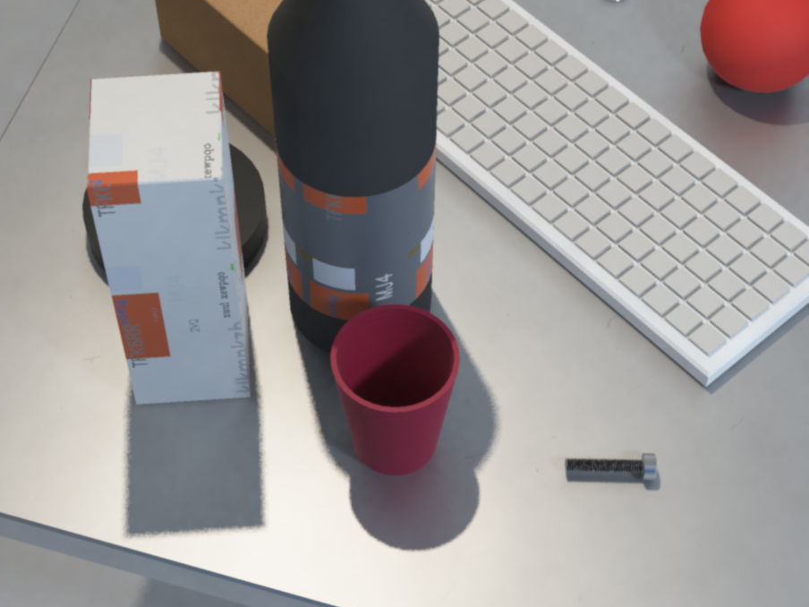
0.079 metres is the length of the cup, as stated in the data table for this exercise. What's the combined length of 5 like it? 0.395 metres
